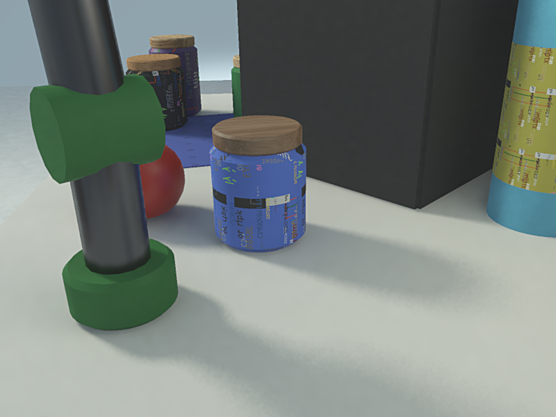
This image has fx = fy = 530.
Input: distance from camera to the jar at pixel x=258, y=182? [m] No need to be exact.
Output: It's 0.4 meters away.
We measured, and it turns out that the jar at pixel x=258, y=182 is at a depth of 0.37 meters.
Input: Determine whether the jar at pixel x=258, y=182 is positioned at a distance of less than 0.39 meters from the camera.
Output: yep
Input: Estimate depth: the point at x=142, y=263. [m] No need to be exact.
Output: Depth: 0.32 meters.
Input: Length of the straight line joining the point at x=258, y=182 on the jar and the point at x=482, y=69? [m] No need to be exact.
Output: Straight line: 0.25 meters.
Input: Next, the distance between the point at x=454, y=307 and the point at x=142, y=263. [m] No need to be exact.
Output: It comes to 0.19 meters.
